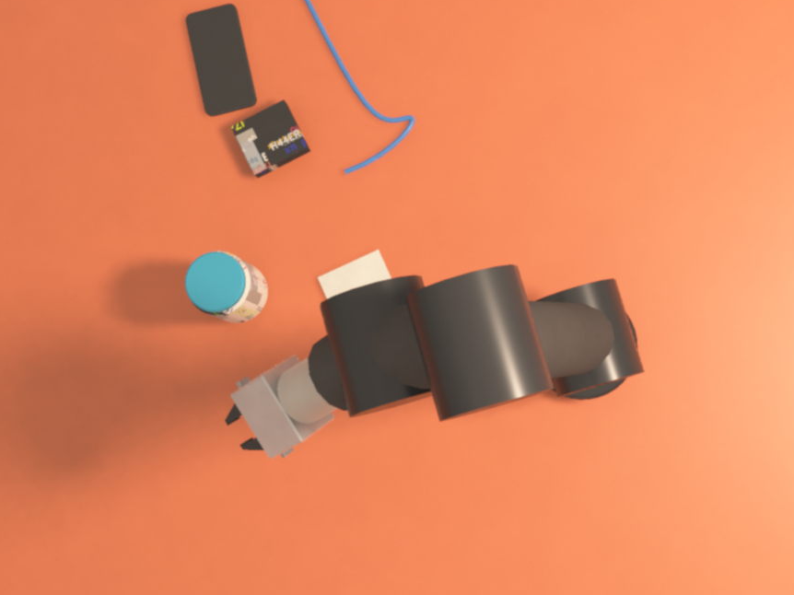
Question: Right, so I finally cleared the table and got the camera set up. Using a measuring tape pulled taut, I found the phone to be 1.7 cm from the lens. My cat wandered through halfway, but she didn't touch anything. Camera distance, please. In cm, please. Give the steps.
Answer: 1.7 cm can't be right, so I'll go by the picture.
Actual span ~ 14.2 cm
Edge pixels: (209, 8), (232, 111)
Apparent span = sqrt((232 - 209)**2 + (111 - 8)**2) = 106 px
Focal length ~ 1310 px
Distance = focal length * actual span / apparent span = 1310 * 14.2 / 106 = 175.5 cm
